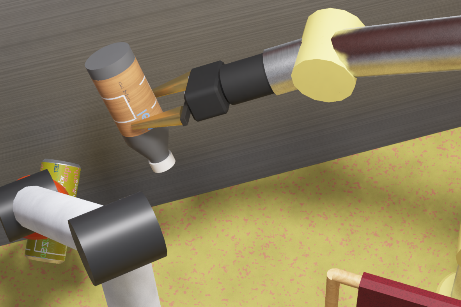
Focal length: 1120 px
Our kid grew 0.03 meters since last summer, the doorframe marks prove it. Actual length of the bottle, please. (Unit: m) 0.17 meters
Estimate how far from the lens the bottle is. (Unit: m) 1.28 meters
